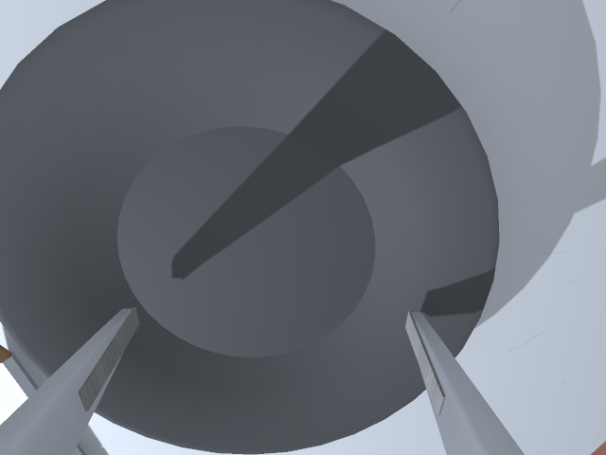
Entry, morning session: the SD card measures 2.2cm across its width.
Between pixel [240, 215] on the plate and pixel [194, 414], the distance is 9cm.
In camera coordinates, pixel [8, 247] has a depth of 11.9cm.
